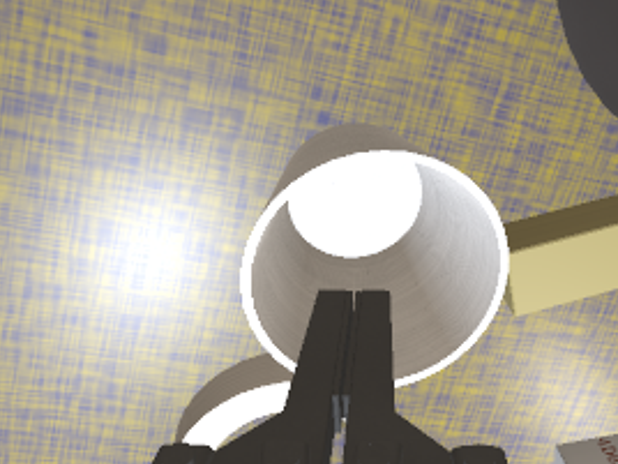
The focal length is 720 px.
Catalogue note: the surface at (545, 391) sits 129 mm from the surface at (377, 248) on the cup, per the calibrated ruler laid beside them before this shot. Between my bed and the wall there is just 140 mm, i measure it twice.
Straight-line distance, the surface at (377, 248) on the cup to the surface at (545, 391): 129 mm.
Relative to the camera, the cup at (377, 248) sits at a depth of 323 mm.
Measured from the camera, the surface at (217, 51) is 288 mm away.
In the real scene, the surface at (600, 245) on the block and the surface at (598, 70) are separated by 78 mm, point to point.
